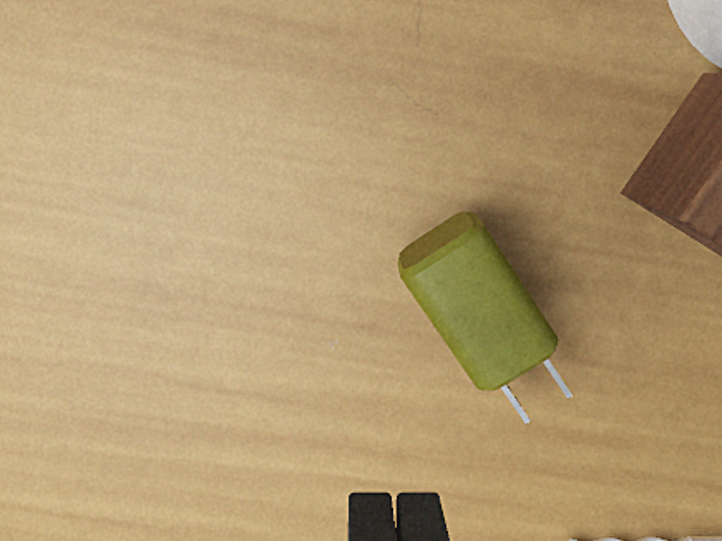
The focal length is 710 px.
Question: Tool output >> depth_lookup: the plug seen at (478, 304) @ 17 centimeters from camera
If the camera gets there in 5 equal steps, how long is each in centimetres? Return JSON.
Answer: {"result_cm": 3.4}

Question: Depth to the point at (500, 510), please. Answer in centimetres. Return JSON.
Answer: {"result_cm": 21.3}

